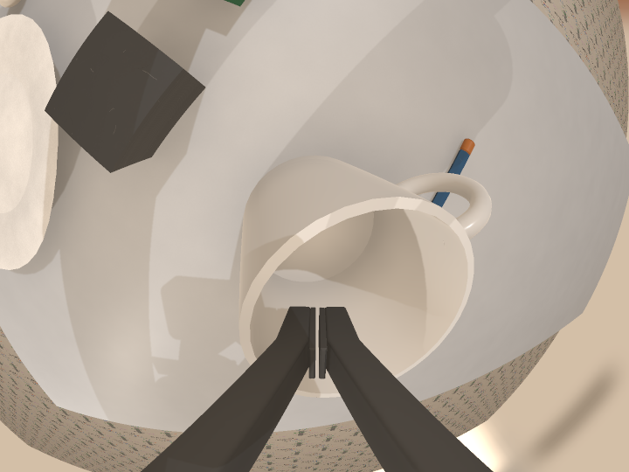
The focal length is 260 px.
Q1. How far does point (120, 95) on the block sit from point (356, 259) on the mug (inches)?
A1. around 6 inches

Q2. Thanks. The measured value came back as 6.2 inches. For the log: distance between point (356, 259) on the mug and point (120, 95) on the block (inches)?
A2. 6.2 inches

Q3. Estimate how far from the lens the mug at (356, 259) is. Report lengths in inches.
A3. around 6.7 inches

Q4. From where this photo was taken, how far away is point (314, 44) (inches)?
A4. around 4.5 inches

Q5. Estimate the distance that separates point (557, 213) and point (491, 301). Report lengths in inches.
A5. around 5.8 inches

